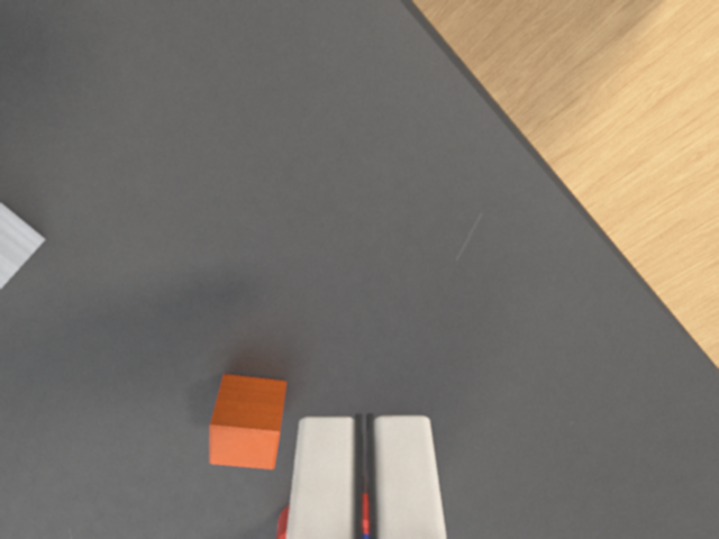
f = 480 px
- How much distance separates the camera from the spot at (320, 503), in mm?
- 96 millimetres
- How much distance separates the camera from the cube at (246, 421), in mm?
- 221 millimetres
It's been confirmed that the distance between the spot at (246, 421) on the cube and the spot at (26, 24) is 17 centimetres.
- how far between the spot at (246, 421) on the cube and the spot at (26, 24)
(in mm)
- 170 millimetres
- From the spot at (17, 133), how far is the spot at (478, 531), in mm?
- 365 millimetres
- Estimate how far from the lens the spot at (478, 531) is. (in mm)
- 351 millimetres
